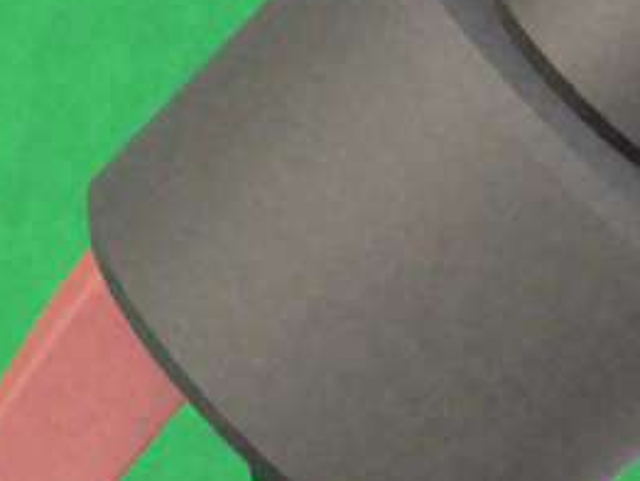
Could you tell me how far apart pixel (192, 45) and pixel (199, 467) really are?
341 millimetres

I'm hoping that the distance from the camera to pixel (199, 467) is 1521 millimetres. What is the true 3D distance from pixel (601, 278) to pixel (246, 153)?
52 millimetres

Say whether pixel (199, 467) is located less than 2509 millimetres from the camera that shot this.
No

